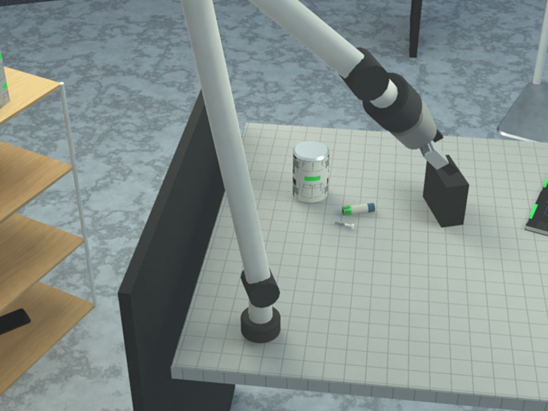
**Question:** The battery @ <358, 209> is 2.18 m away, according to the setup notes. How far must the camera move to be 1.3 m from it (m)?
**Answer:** 0.88

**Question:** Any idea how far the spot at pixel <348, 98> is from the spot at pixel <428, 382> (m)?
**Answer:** 3.26

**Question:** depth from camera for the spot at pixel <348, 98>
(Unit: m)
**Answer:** 4.87

